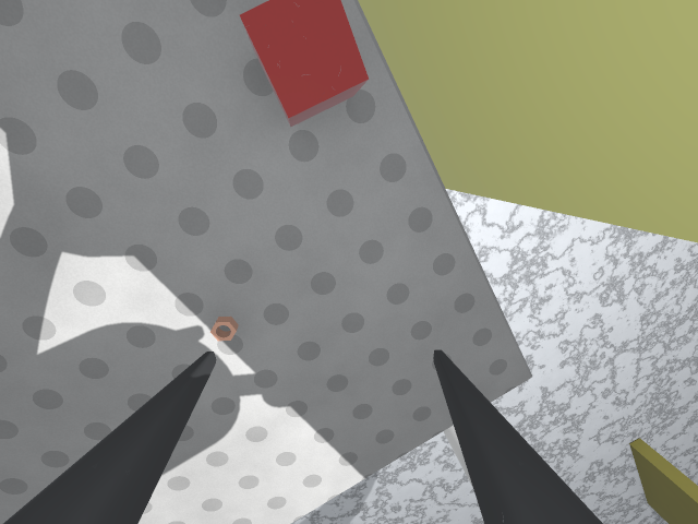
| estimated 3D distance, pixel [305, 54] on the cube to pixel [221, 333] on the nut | 0.114 m |
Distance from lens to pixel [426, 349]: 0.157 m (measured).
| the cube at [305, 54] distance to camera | 0.08 m |
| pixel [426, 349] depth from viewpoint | 0.157 m |
